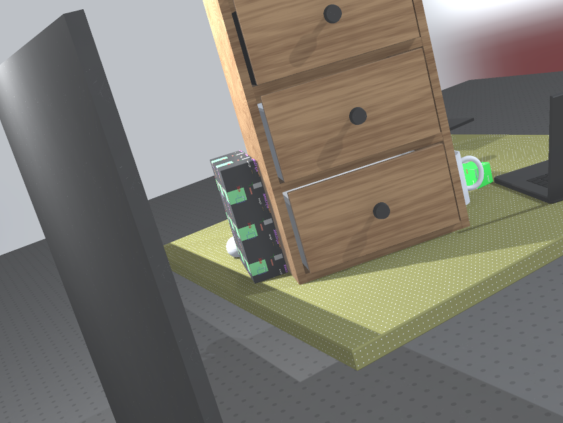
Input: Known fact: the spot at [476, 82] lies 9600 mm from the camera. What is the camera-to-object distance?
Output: 9600 mm
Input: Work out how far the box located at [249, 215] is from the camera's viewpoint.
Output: 1602 mm
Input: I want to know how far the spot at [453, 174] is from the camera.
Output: 1578 mm
